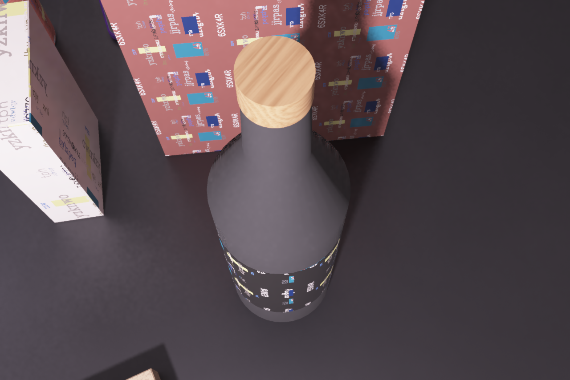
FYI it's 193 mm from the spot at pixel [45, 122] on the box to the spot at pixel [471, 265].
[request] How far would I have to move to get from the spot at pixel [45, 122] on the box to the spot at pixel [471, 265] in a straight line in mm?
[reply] 193
